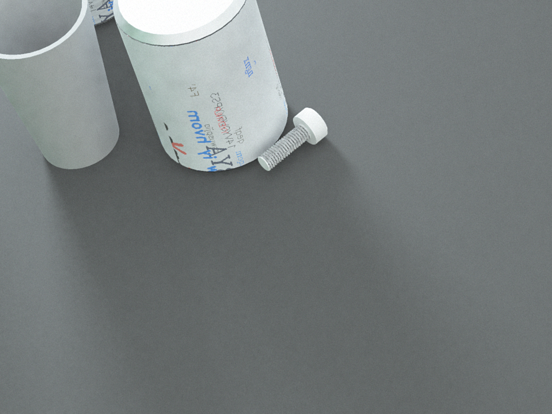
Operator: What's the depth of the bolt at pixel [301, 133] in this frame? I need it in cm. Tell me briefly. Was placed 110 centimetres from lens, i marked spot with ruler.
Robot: Using the given value, 110 centimetres.
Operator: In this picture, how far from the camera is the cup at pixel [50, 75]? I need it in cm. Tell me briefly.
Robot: 106.7 centimetres from the camera.
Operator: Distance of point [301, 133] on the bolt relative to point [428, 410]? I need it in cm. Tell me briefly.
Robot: I get 19.5 centimetres.
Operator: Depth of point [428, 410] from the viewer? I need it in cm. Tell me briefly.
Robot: 98.2 centimetres.
